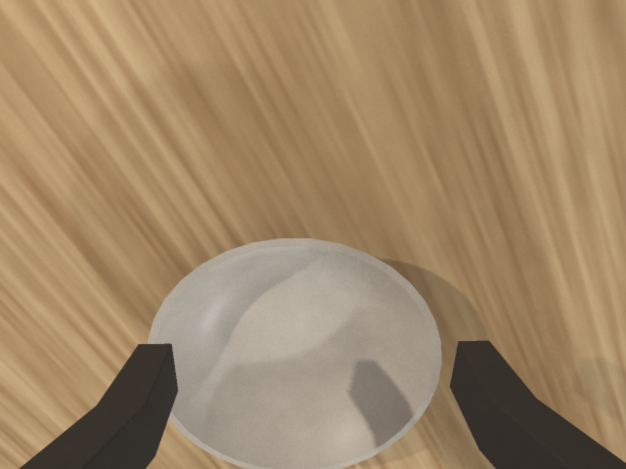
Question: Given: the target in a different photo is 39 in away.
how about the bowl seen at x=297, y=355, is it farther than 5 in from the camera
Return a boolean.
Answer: true

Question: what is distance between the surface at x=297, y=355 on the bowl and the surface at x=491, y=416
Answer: roughly 4.1 in

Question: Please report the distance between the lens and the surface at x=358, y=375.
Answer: roughly 7.6 in

